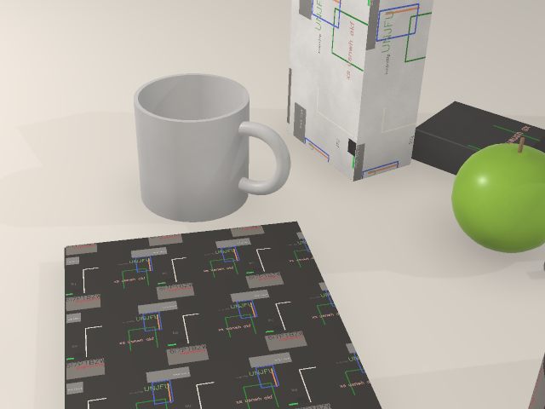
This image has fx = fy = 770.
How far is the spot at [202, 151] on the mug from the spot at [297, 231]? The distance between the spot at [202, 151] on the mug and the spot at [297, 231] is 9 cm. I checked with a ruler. 9 cm.
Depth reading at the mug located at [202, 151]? 55.3 cm.
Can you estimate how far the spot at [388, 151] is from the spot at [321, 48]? 10.2 cm.
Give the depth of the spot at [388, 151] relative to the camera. 64.5 cm.
